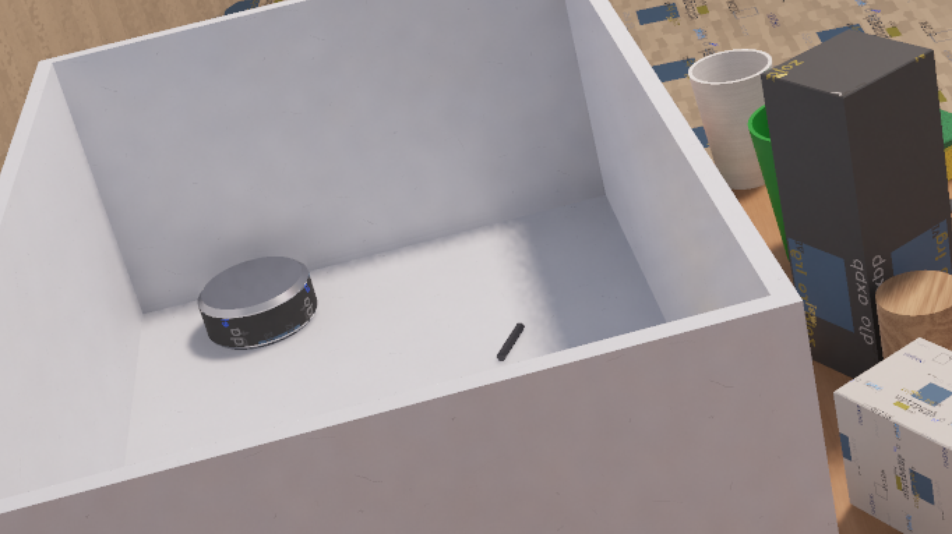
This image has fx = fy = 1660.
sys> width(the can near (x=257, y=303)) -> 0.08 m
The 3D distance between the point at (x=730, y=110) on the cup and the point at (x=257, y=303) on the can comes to 0.37 m.
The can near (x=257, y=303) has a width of 0.08 m.
